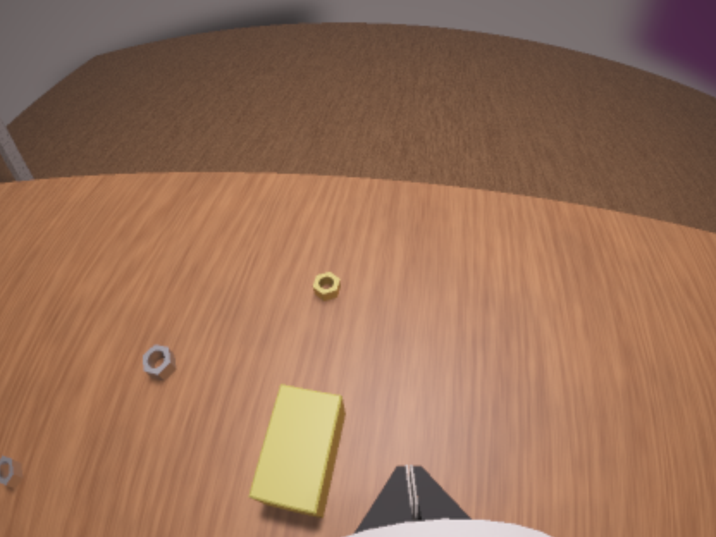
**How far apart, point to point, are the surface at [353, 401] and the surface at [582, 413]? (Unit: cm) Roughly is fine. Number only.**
14

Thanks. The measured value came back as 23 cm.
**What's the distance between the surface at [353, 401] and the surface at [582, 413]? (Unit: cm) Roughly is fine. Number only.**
23

